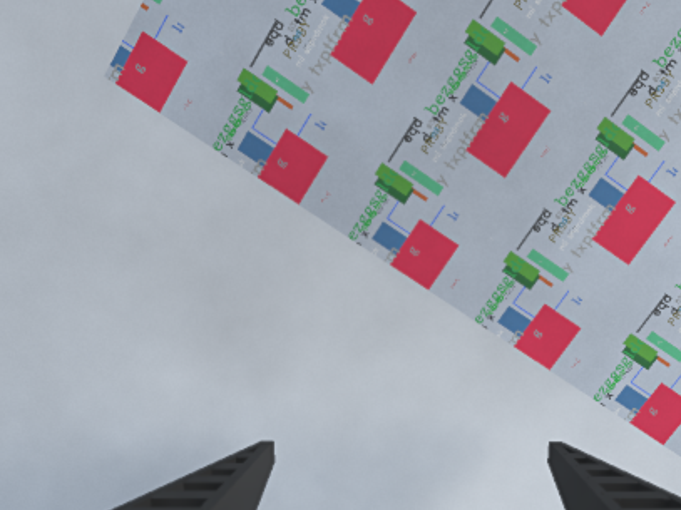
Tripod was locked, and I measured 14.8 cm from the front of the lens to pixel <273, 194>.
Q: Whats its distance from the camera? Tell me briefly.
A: Measured from the camera, pixel <273, 194> is 14.8 cm away.
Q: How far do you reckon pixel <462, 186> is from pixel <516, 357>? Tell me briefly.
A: The Euclidean distance from pixel <462, 186> to pixel <516, 357> measures 5.6 cm.
